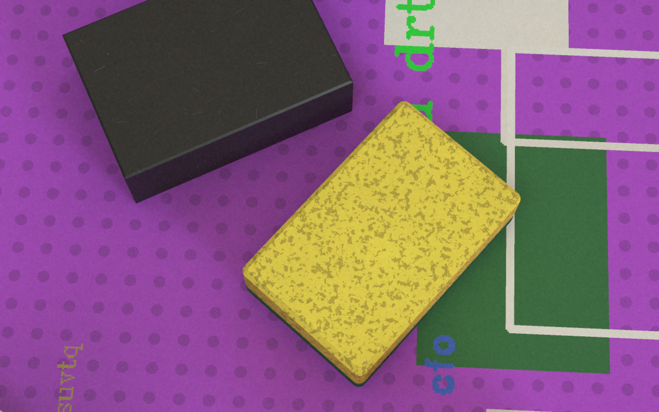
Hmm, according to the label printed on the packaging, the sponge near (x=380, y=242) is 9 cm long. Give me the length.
9 cm
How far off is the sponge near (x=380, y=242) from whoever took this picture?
47.2 cm
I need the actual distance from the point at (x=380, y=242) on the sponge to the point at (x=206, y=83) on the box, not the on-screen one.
8.6 cm
